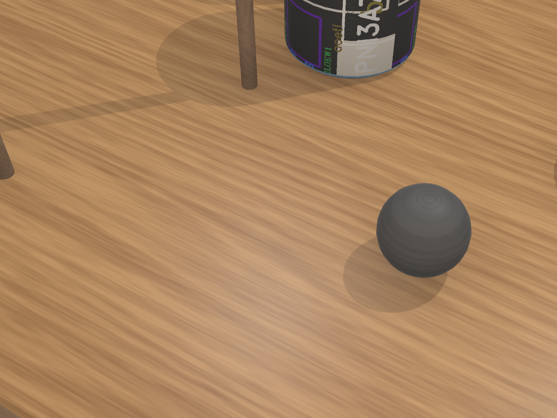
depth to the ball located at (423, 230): 31 centimeters.
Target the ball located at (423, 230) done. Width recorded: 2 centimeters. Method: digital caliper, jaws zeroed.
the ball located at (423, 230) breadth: 2 centimeters.
